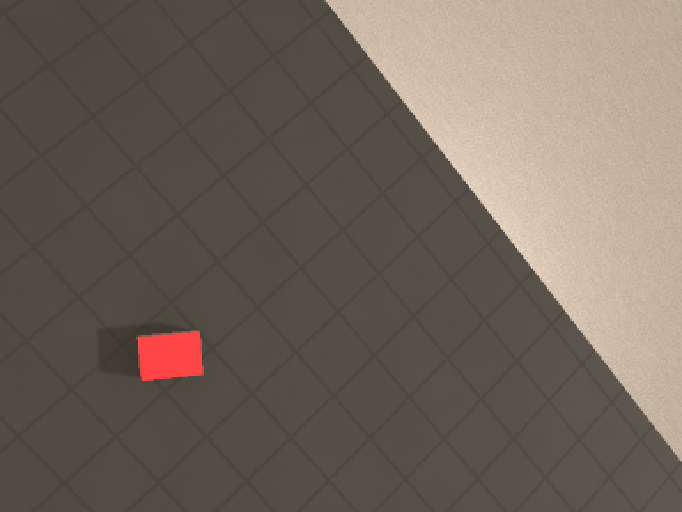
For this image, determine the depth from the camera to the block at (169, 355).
346 millimeters

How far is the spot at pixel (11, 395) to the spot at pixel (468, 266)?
272 millimeters

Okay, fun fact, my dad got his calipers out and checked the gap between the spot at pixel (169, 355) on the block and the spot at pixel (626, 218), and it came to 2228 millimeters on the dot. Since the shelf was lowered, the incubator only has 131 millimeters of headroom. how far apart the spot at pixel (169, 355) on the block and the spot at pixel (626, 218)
2228 millimeters

